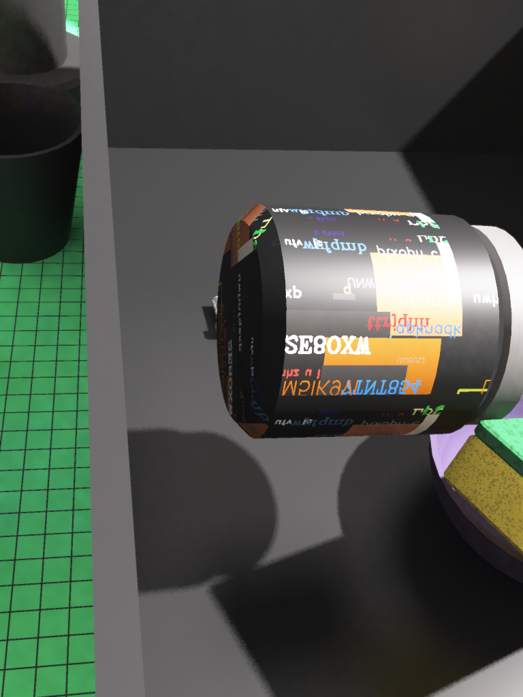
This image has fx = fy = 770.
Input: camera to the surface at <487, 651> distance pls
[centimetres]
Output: approximately 34 centimeters
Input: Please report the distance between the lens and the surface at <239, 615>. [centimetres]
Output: approximately 33.8 centimeters
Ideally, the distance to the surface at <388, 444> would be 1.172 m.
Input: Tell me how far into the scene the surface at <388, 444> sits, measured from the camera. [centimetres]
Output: approximately 41.6 centimeters
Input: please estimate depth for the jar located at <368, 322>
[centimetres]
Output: approximately 24.8 centimeters
